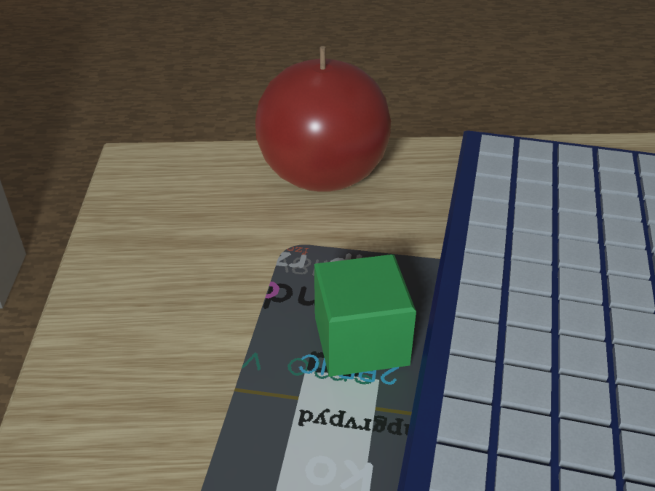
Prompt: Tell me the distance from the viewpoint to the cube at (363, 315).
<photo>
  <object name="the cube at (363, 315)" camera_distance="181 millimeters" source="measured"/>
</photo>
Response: The answer is 181 millimeters.

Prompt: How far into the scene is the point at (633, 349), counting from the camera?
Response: That's 185 millimeters.

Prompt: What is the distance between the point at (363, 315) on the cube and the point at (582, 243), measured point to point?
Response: It comes to 79 millimeters.

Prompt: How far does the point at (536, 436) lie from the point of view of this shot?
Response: The depth is 165 millimeters.

